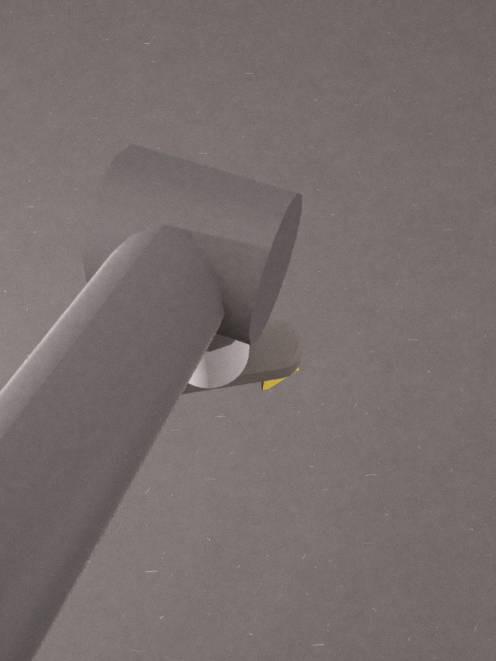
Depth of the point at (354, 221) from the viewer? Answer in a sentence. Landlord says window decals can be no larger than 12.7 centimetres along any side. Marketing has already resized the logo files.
That's 92.2 centimetres.

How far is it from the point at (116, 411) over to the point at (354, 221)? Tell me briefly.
Close to 75.9 centimetres.

